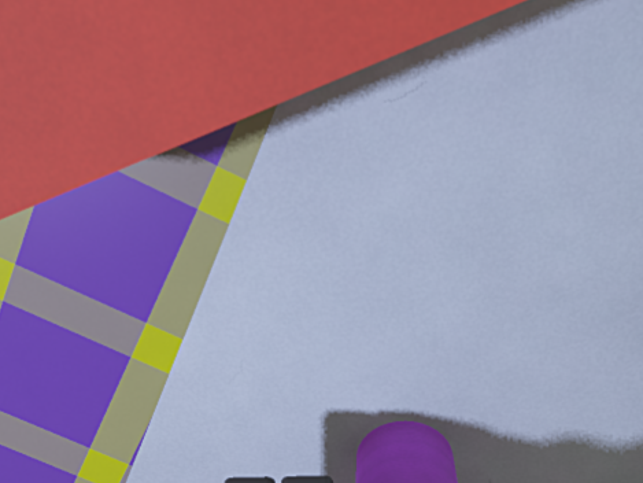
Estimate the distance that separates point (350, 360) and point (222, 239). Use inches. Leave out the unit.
1.4
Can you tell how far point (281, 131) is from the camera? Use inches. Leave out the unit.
4.6
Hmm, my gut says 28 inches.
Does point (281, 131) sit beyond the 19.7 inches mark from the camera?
No
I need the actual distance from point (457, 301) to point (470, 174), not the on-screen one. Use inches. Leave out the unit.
1
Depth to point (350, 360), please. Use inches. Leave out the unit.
5.3
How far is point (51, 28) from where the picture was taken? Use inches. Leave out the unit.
3
